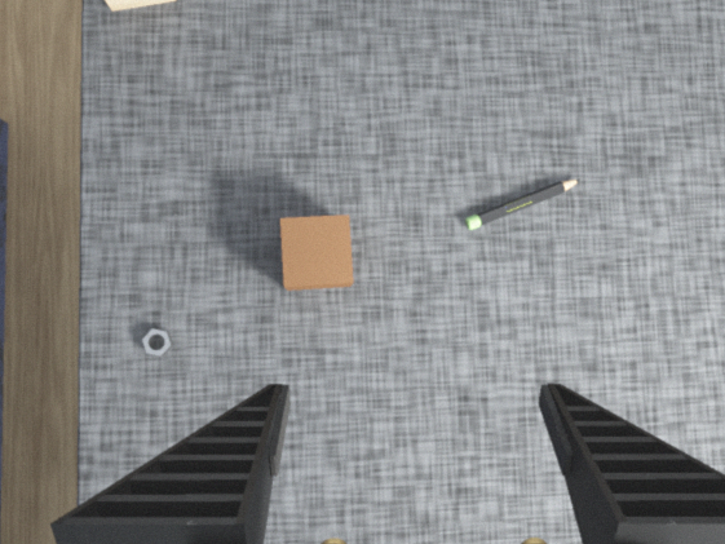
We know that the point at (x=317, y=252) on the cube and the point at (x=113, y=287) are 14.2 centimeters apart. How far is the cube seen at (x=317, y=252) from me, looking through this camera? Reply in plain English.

The range from the camera to the cube seen at (x=317, y=252) is 40.6 centimeters.

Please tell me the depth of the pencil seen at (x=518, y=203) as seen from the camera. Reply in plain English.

Seen from the camera, the pencil seen at (x=518, y=203) lies at a depth of 45.2 centimeters.

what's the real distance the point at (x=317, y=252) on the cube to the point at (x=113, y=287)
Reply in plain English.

The distance from the point at (x=317, y=252) on the cube to the point at (x=113, y=287) is 14.2 centimeters.

